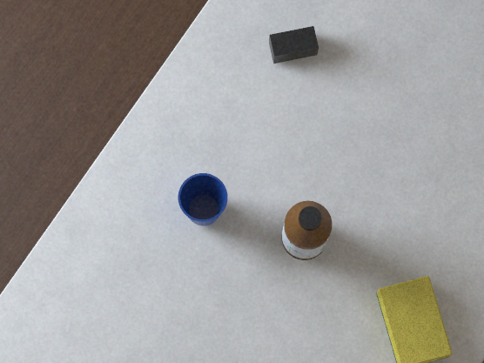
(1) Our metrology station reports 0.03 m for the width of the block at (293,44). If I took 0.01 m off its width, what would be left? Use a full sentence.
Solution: It works out to 0.02 m.
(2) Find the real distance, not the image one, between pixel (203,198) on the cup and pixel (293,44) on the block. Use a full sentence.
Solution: The distance from pixel (203,198) on the cup to pixel (293,44) on the block is 0.19 m.
